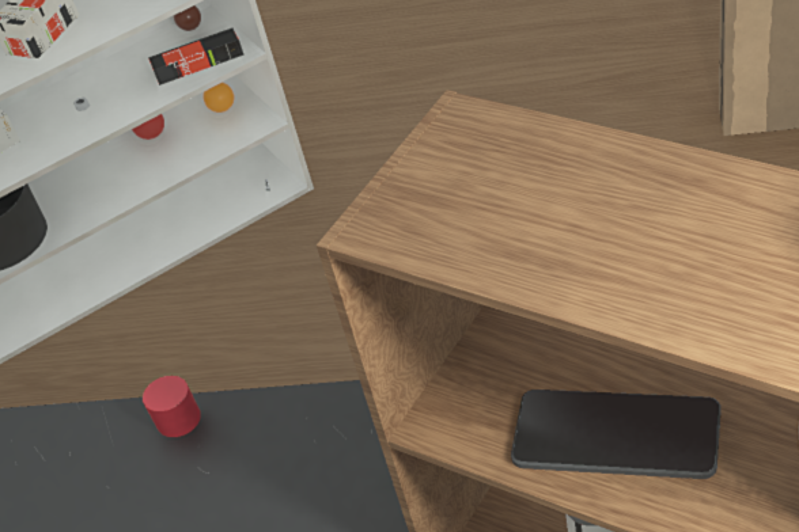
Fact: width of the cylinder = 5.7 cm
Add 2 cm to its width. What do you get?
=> That would be 7.7 cm.
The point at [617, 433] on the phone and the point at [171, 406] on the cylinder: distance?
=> It comes to 66.8 cm.
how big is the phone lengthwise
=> 19 cm.
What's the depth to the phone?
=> It's 117.5 cm away.
